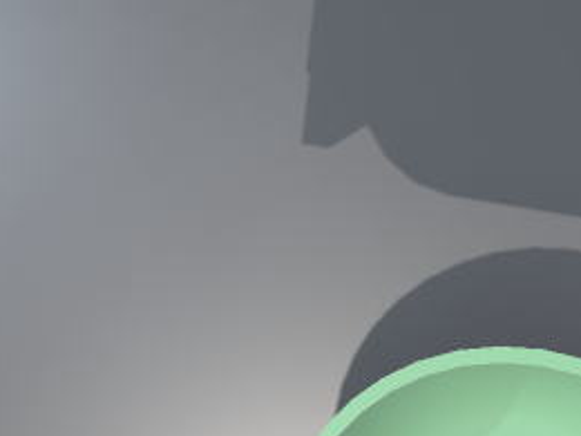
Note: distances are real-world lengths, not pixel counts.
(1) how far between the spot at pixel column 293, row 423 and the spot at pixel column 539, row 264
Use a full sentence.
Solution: A string stretched from the spot at pixel column 293, row 423 to the spot at pixel column 539, row 264 would measure 0.064 meters.
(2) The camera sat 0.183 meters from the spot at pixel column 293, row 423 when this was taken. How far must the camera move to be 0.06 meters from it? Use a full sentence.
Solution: That comes to 0.123 meters.
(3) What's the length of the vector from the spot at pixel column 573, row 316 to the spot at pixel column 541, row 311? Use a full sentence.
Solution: Between the spot at pixel column 573, row 316 and the spot at pixel column 541, row 311, the distance is 0.006 meters.
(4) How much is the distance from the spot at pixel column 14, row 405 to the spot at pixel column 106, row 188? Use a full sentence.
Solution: Between the spot at pixel column 14, row 405 and the spot at pixel column 106, row 188, the distance is 0.06 meters.
